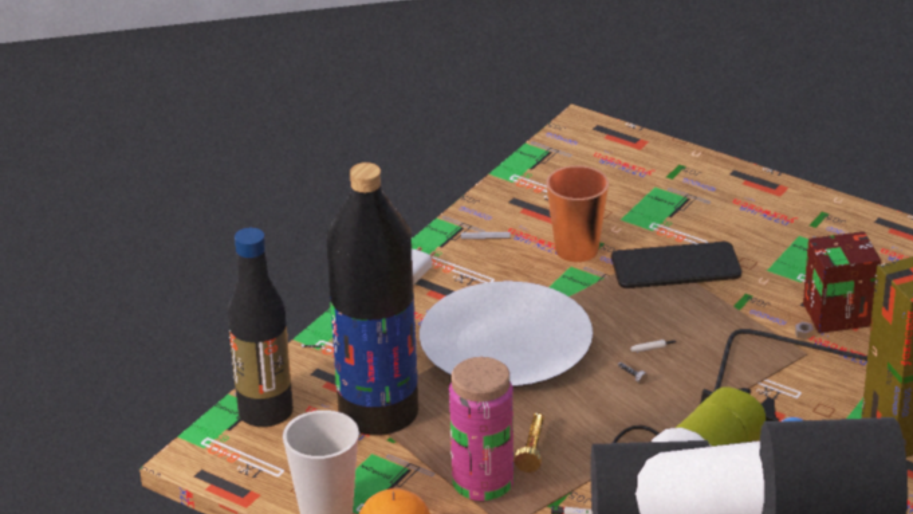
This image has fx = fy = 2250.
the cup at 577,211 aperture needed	0.06 m
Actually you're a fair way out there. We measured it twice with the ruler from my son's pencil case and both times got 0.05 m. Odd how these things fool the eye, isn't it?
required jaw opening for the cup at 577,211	0.05 m
